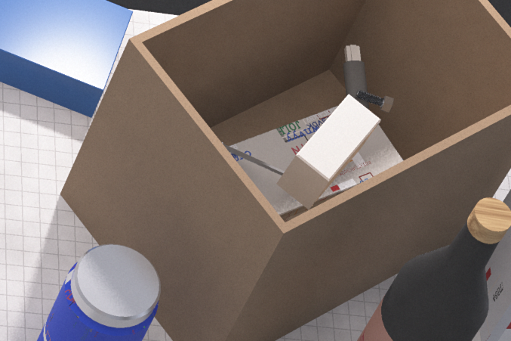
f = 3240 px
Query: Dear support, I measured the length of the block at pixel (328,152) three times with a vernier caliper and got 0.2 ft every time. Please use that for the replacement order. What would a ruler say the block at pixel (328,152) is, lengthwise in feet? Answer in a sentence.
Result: It's 0.2 ft long.
